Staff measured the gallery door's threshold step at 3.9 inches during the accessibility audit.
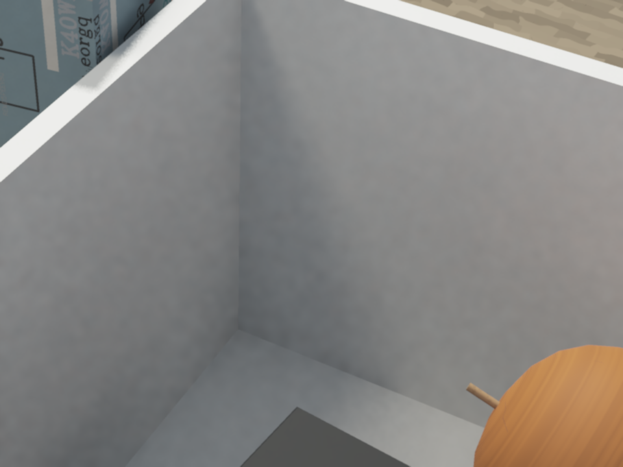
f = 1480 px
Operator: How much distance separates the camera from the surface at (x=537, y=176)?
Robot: 19.1 inches
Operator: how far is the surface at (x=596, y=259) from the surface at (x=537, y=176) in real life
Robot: 1.4 inches
